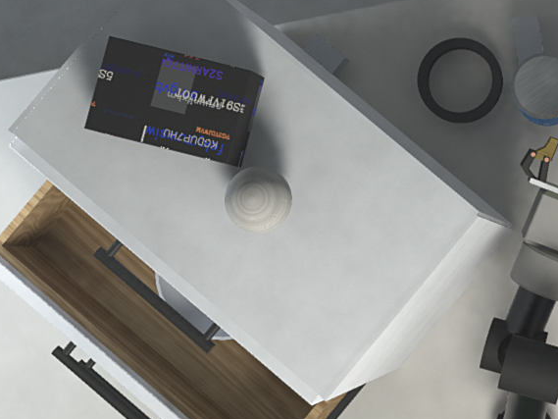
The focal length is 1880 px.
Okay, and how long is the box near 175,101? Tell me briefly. 0.13 m.
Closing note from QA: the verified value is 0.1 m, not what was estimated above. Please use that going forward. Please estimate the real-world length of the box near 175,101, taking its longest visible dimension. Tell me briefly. 0.1 m, as you mentioned.
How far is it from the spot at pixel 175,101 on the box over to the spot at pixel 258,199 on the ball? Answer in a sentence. It comes to 0.08 m.
